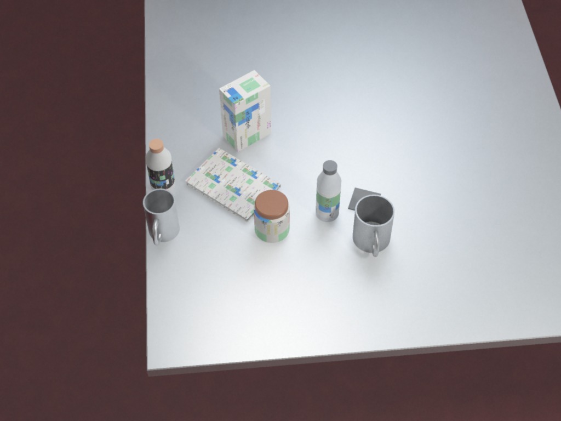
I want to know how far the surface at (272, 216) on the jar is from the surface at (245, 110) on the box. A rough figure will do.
1 foot.
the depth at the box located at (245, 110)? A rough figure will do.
7 feet.
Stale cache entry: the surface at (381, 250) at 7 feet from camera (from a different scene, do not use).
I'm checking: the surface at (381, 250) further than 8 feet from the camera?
No.
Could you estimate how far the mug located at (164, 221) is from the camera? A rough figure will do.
6 feet.
